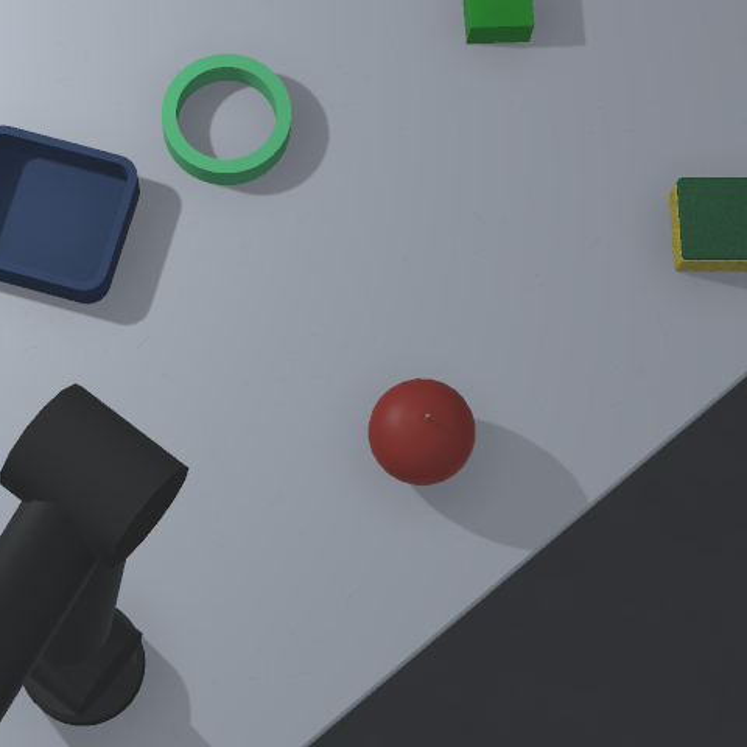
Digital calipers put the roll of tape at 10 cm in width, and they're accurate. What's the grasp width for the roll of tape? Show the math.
Real span = 10.0 cm (your figure)
Answer: 10.0 cm
